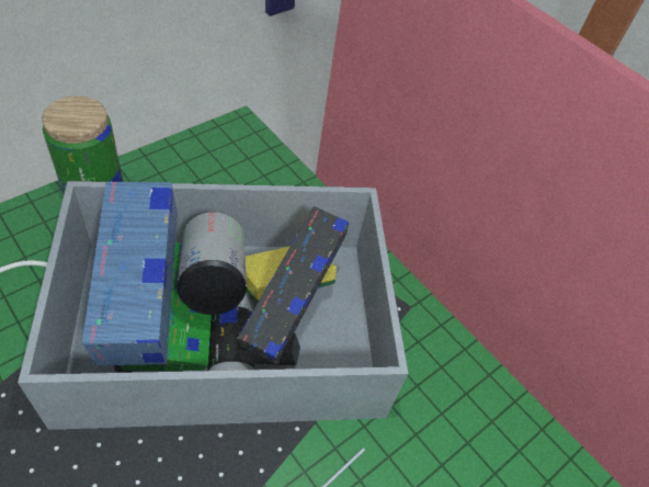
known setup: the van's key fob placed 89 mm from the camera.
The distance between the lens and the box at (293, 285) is 665 mm.
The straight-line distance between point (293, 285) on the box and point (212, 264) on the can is 91 mm.
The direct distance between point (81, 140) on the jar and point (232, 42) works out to 2086 mm.
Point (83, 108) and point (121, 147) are 1523 mm apart.
